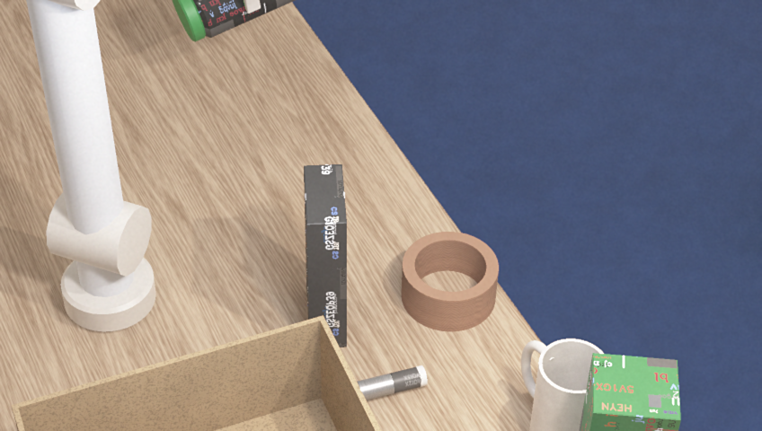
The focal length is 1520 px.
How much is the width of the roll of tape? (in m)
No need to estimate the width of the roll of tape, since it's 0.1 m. 0.1 m, as you mentioned.
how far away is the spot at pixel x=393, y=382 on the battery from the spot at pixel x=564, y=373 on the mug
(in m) It comes to 0.18 m.
